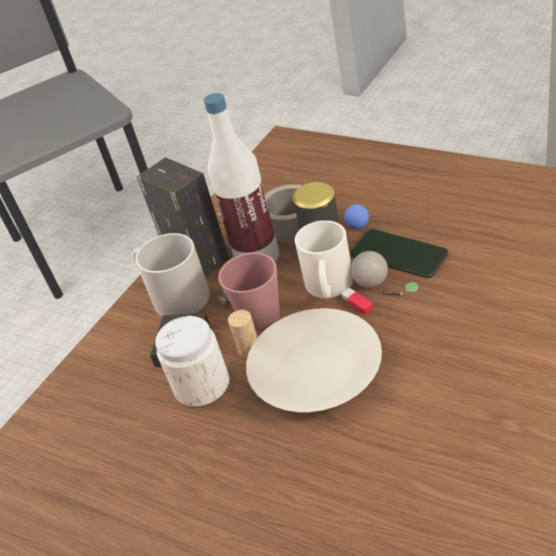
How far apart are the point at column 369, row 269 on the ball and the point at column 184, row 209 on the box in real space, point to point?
30 cm.
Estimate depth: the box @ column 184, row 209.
124 cm.
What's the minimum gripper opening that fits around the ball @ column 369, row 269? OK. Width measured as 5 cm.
5 cm.
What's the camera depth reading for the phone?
120 cm.
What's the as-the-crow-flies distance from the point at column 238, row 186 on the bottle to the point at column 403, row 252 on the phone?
26 cm.
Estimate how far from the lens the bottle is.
112 cm.
